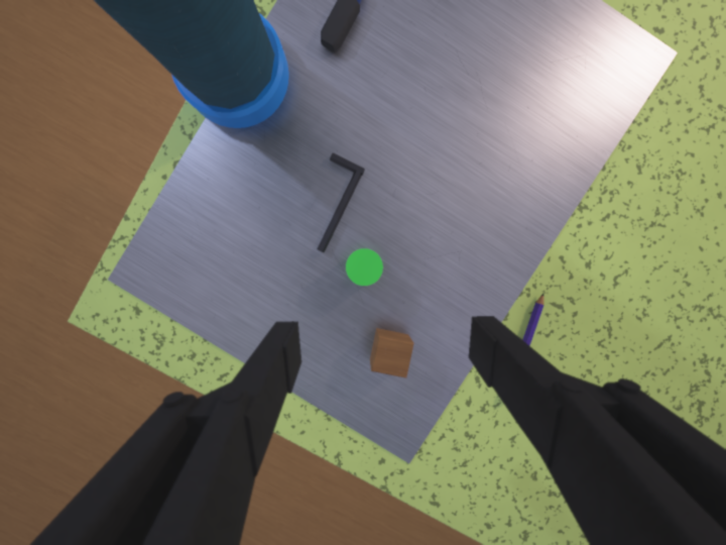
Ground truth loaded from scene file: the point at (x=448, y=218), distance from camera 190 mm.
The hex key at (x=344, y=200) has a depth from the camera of 184 mm.
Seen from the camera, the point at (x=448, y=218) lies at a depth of 190 mm.
